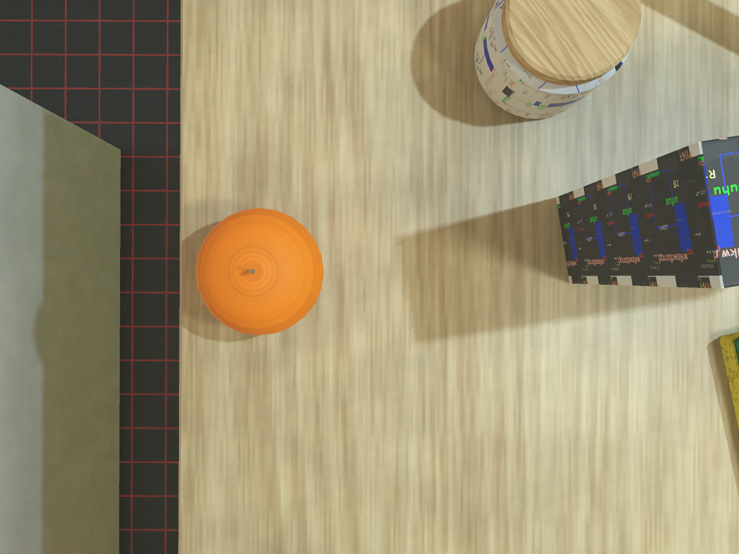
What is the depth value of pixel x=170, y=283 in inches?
About 49.6 in
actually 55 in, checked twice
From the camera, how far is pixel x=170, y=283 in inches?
55 in
